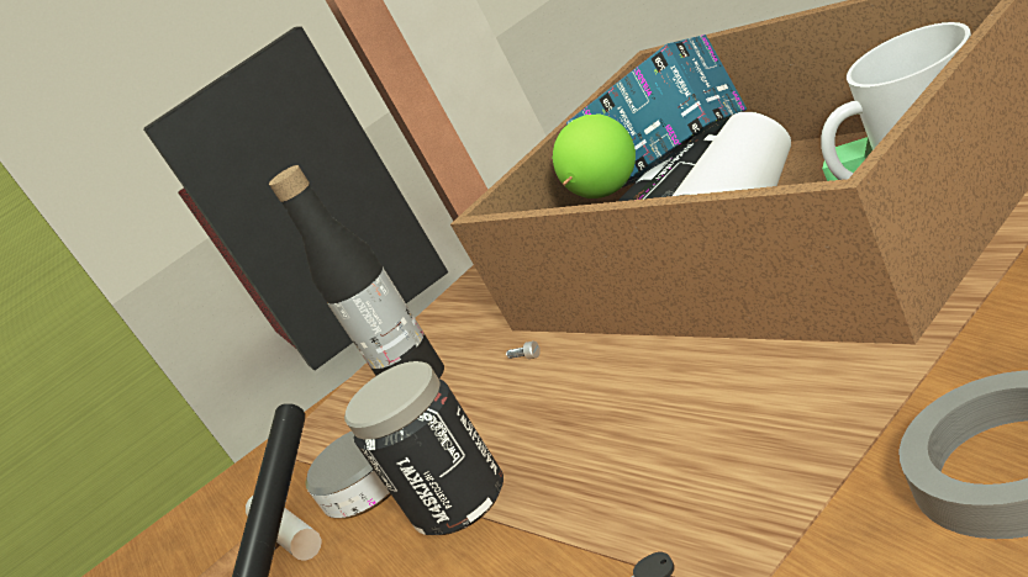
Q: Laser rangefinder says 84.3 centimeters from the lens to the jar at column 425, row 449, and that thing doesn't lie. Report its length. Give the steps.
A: Distance from the camera ≈ 84.3 cm (from the question)
Endpoints: (377, 377), (473, 522)
Size in pixels = √((473 - 377)² + (522 - 377)²) = 174 px
Focal length ≈ 1100 px
Physical size = distance from the camera · size in pixels / focal length = 84.3 · 174 / 1100 = 13.3 cm
